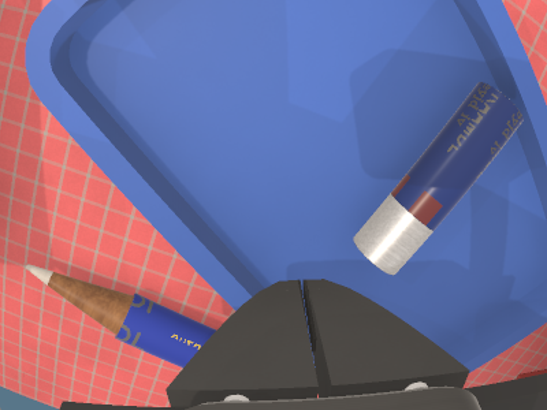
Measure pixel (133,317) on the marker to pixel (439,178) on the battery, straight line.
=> Roughly 0.108 metres
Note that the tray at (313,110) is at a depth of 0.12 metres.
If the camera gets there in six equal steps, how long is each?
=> 0.02 metres
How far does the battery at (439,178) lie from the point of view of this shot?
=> Roughly 0.113 metres
